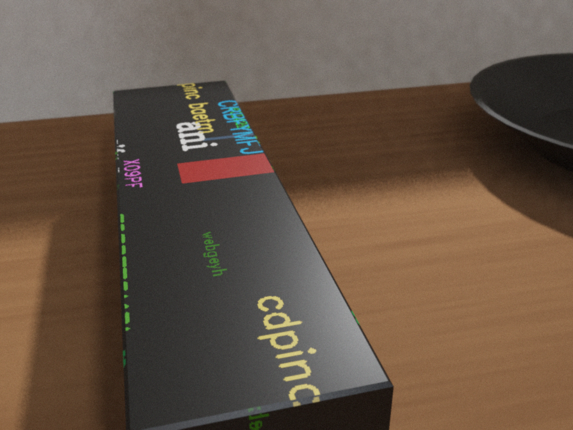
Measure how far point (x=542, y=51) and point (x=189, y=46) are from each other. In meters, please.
0.249 m
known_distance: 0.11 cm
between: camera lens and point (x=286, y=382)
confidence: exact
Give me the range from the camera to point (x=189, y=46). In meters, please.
0.387 m
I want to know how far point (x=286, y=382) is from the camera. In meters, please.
Roughly 0.111 m. The 0.11 cm figure must have the wrong number or unit.
